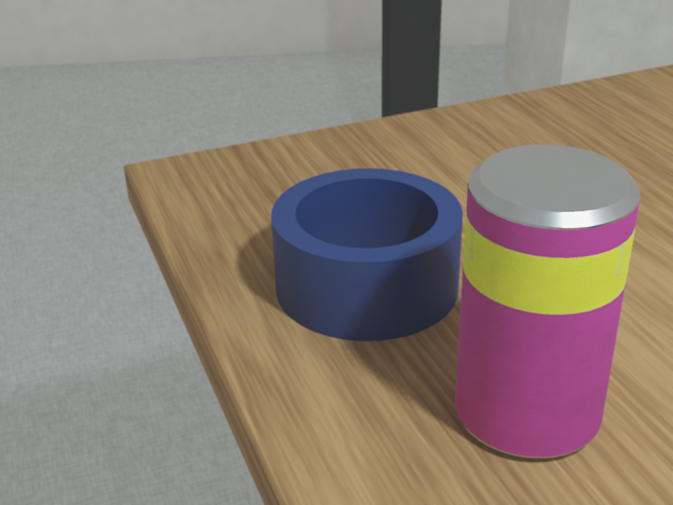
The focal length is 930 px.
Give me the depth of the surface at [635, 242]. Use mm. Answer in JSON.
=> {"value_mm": 552}
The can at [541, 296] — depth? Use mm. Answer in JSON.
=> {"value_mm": 354}
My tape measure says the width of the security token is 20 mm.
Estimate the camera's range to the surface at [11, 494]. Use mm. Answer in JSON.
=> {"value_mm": 1315}
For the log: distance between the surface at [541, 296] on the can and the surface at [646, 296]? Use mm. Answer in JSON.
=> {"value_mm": 176}
